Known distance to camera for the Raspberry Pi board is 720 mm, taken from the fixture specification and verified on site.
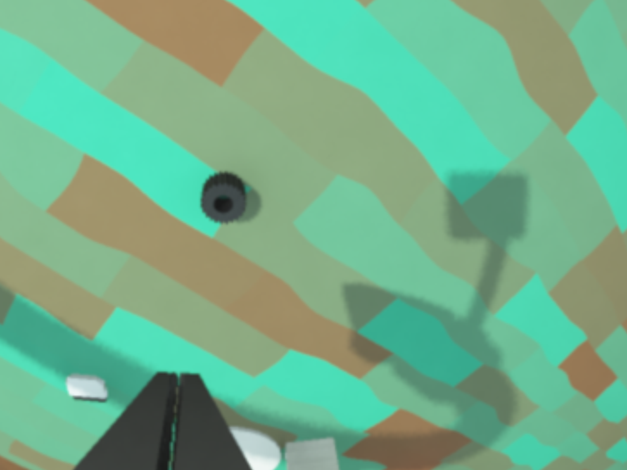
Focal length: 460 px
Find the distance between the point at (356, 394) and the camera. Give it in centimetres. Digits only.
38.7
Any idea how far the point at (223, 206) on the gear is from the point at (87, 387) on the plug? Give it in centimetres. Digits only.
20.9
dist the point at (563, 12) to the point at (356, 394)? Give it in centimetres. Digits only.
33.5
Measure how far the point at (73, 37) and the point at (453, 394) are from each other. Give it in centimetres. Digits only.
42.4
